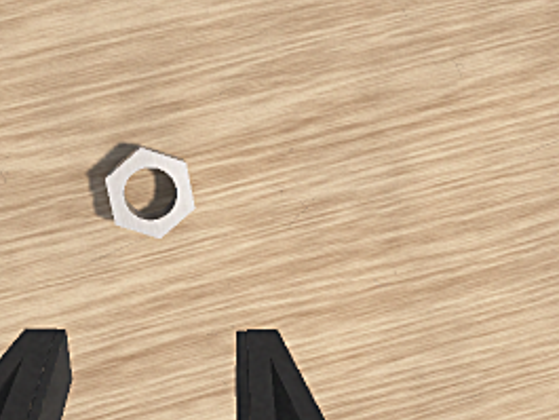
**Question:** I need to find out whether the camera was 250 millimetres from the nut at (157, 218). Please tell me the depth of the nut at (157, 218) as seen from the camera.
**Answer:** I'd estimate 232 millimetres.

